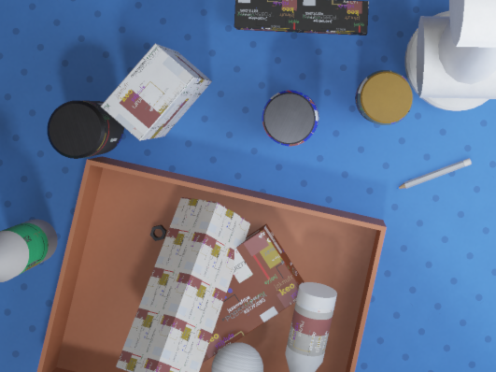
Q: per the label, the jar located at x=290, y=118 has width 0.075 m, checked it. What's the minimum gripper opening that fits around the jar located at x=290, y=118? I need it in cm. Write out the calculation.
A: True size = 7.5 cm (from the question)
No estimate is needed, so the answer is 7.5 cm.
